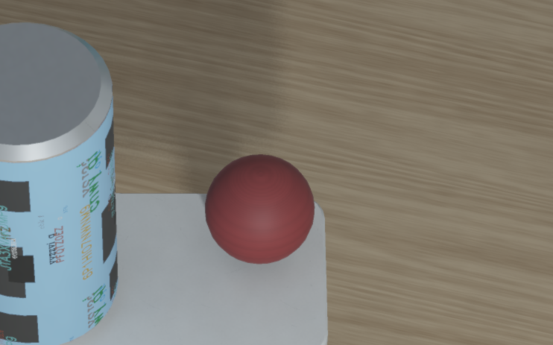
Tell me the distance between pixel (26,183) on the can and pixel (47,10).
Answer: Around 38.8 cm, point to point.
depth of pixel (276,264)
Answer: Looks like 124 cm.
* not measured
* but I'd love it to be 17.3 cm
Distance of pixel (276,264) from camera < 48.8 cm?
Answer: nope
